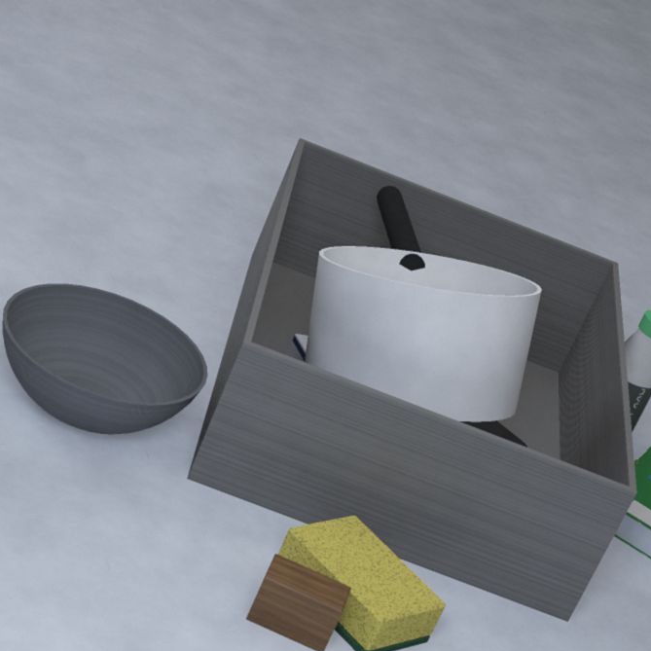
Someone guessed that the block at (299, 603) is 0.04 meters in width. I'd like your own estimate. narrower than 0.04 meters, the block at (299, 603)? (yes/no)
no

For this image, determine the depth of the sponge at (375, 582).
1.46 meters

